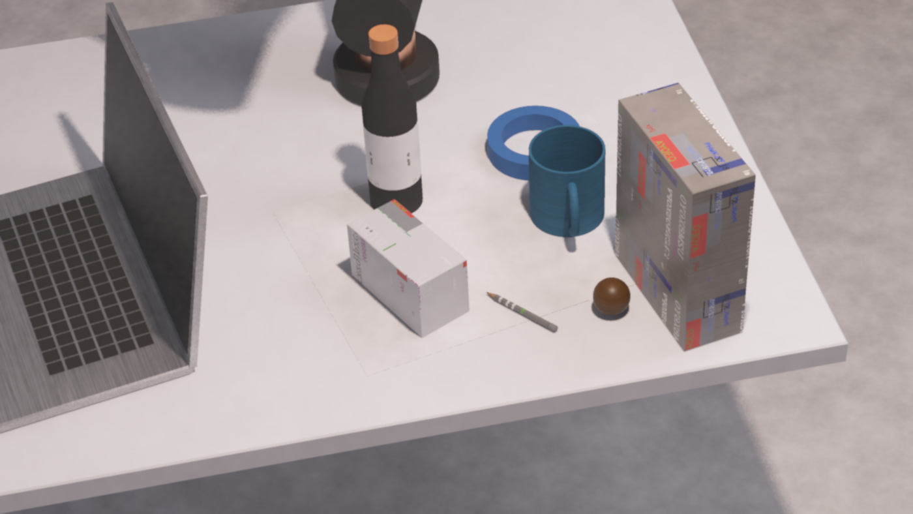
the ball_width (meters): 0.04
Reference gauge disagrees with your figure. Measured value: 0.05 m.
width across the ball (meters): 0.05
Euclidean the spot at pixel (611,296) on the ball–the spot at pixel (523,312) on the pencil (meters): 0.12
